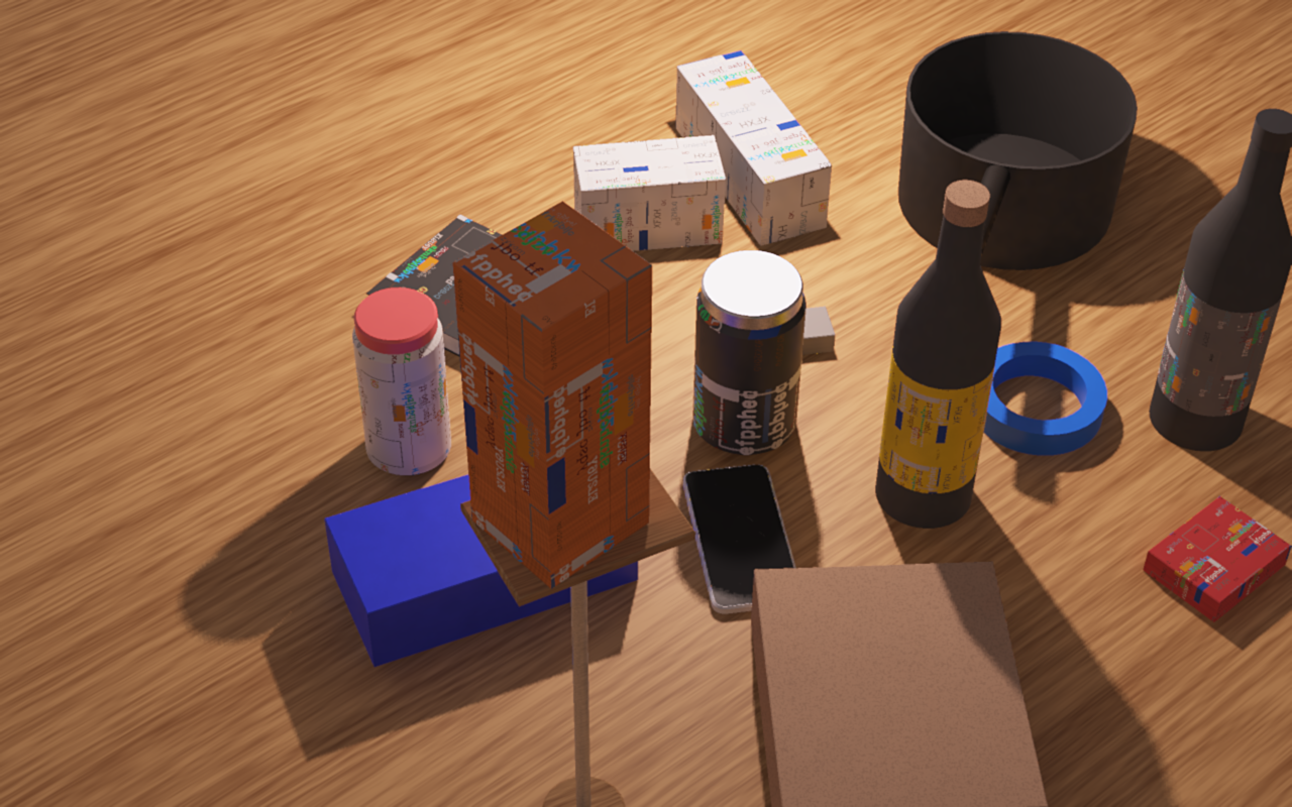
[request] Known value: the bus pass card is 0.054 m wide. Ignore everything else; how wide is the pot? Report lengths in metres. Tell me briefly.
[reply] Just about 0.19 m.
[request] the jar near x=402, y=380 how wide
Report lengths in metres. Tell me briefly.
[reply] Just about 0.07 m.
